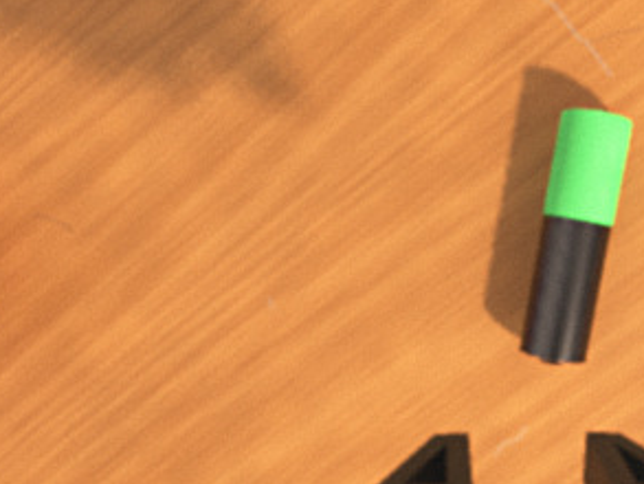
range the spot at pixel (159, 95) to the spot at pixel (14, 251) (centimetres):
5.2
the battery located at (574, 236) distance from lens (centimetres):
14.6
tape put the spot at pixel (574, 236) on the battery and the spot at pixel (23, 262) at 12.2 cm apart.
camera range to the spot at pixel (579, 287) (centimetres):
13.6
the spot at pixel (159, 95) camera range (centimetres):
17.7
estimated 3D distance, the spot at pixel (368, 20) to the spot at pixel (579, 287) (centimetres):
7
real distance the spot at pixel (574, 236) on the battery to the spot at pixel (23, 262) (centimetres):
12.2
